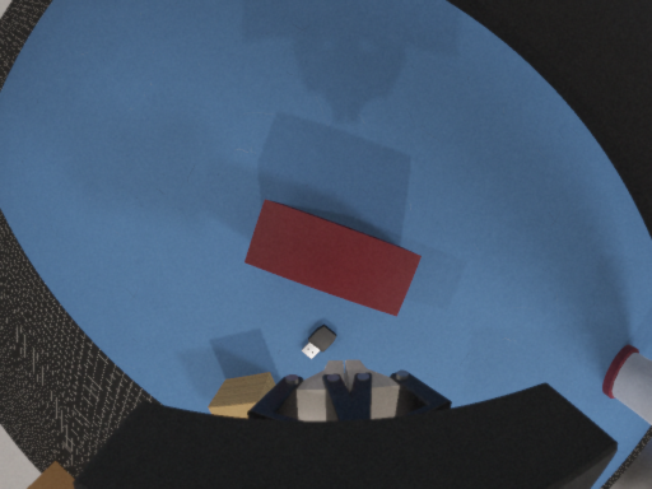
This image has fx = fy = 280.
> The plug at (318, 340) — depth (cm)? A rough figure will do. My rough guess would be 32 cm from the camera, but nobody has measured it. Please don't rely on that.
I'd estimate 23 cm.
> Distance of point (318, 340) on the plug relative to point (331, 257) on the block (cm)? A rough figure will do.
The distance is about 10 cm.
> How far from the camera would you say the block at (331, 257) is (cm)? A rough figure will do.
Maybe 17 cm.
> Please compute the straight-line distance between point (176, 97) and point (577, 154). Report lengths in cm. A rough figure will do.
About 43 cm apart.
